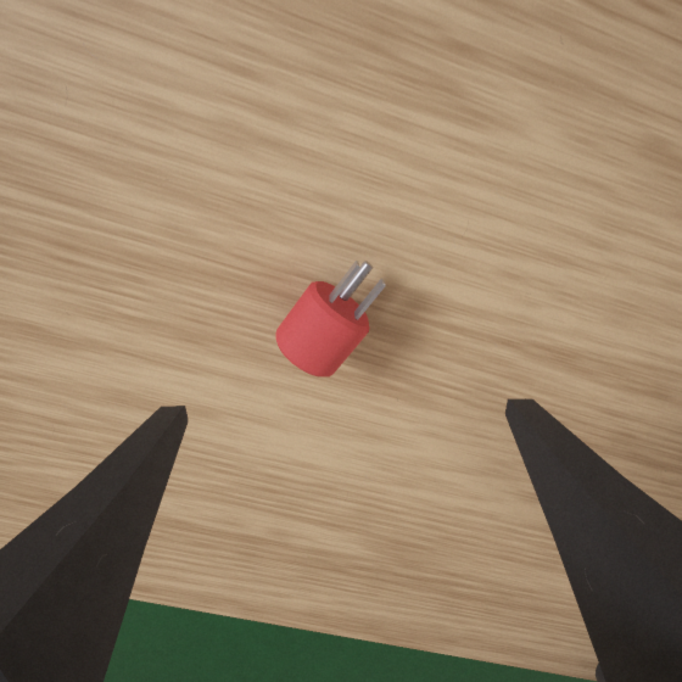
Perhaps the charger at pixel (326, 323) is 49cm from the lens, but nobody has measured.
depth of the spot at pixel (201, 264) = 19.8cm
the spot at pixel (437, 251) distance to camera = 19.6cm
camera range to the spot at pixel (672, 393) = 23.2cm
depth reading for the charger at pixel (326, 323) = 17.6cm
